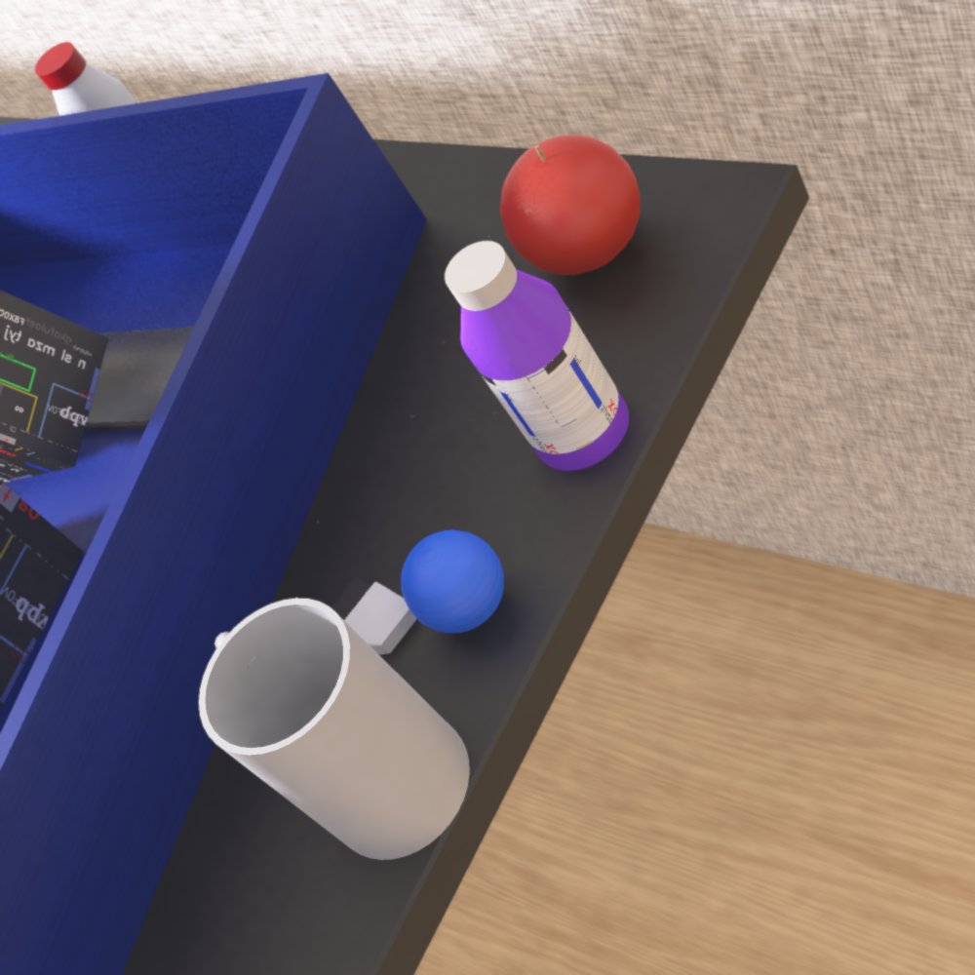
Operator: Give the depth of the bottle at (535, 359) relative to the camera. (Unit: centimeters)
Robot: roughly 70.9 cm
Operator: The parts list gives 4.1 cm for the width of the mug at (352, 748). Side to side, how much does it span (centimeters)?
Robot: 4.1 cm
